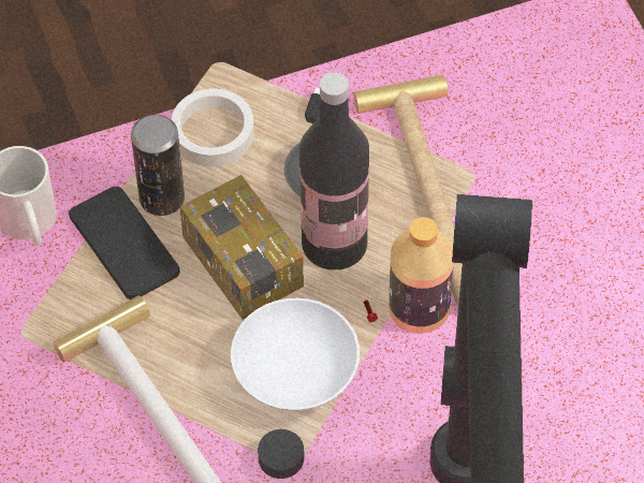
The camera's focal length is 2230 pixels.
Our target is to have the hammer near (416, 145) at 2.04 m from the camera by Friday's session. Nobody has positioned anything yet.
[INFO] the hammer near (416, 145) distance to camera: 2.61 m
